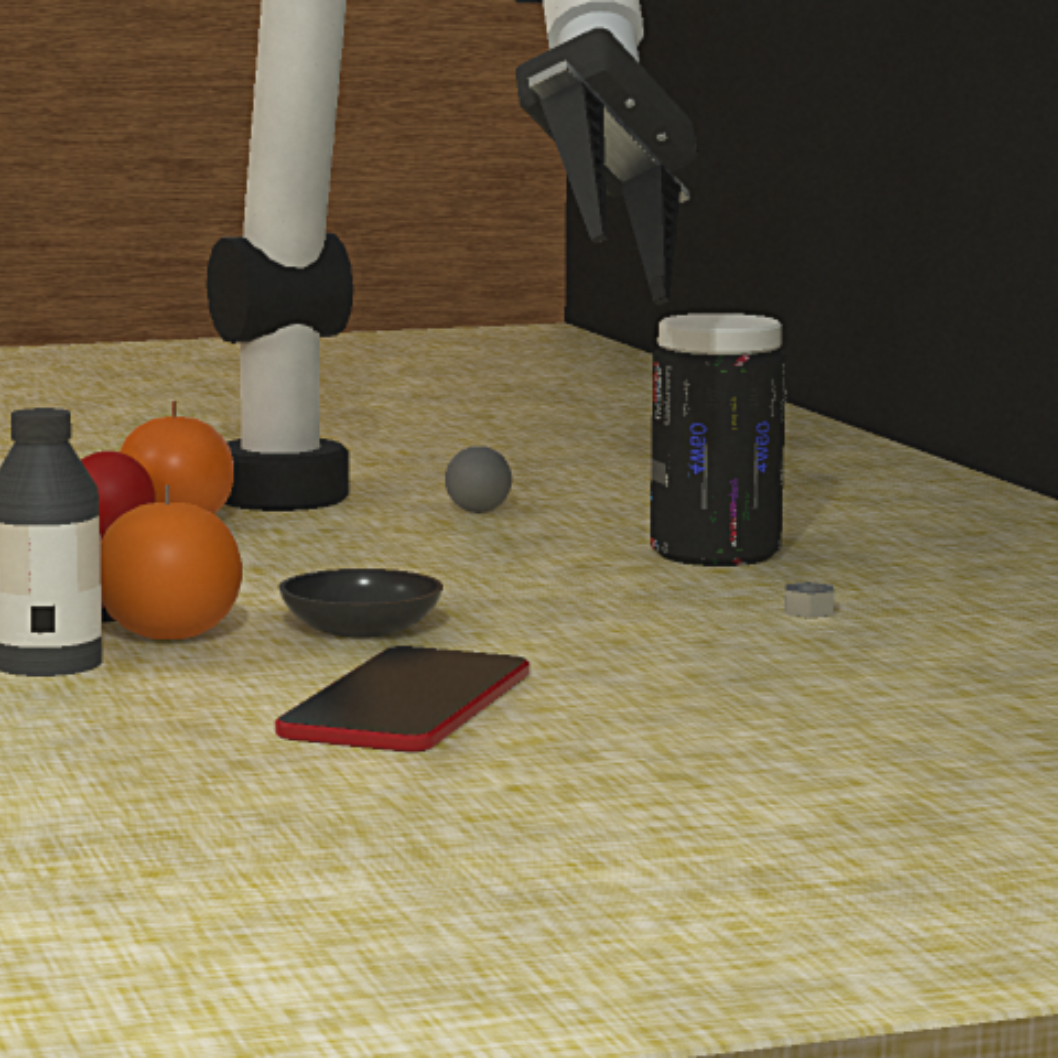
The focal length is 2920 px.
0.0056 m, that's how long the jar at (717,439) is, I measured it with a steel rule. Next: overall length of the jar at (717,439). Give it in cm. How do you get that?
0.0056 m can't be right, so I'll go by the picture.
Depth ≈ 169.6 cm
Edge pixels: (715, 565), (720, 314)
Apparent span = sqrt((720 - 715)^2 + (565 - 314)^2) = 251 px
Actual span = depth * apparent span / focal length = 169.6 * 251 / 2920 = 14.6 cm
